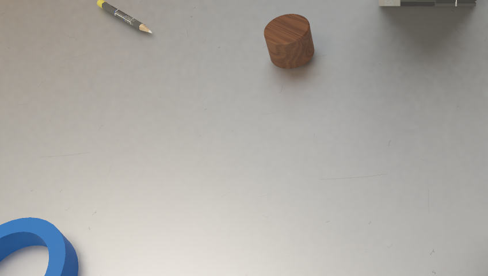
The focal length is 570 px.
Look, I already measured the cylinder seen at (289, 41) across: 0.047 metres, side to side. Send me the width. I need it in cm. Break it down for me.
True size = 4.7 cm (from the question)
Answer: 4.7 cm
